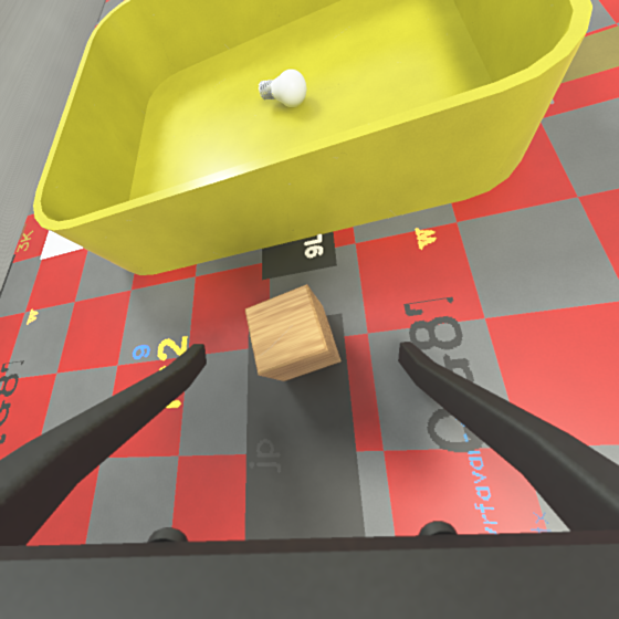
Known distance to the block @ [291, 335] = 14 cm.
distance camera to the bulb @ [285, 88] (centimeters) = 22.7
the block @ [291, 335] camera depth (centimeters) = 14
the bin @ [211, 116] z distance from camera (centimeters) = 27.7
